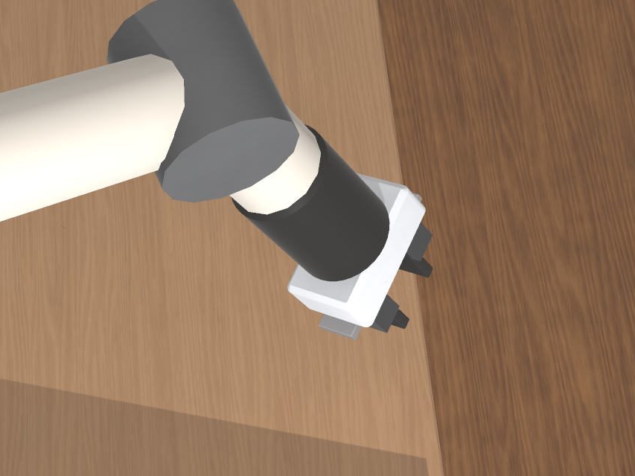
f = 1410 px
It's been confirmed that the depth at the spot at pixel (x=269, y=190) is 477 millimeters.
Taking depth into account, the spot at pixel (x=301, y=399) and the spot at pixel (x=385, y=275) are 256 millimeters apart.
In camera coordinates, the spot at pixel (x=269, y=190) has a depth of 477 millimeters.
